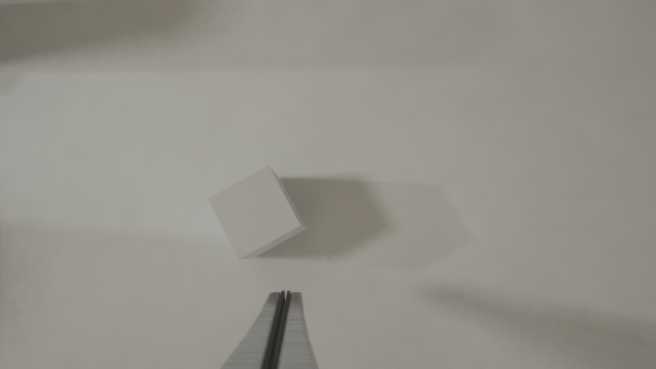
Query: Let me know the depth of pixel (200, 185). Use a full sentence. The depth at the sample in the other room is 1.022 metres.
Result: The distance between the lens and pixel (200, 185) is 0.169 metres.
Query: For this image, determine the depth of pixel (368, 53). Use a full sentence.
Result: The z-distance from the camera to pixel (368, 53) is 0.177 metres.
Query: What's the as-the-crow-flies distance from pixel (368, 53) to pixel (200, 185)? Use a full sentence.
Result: Going straight from pixel (368, 53) to pixel (200, 185) covers 0.097 metres.
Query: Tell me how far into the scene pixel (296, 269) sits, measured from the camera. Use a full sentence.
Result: In camera coordinates, pixel (296, 269) has a depth of 0.162 metres.
